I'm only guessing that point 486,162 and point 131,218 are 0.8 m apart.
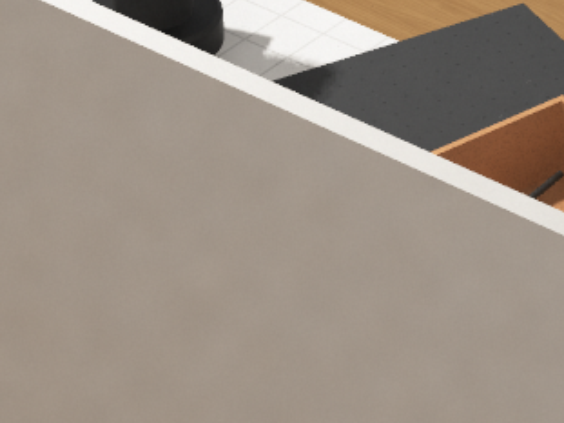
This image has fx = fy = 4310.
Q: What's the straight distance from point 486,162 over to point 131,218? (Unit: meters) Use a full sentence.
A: Taking depth into account, point 486,162 and point 131,218 are 0.6 m apart.
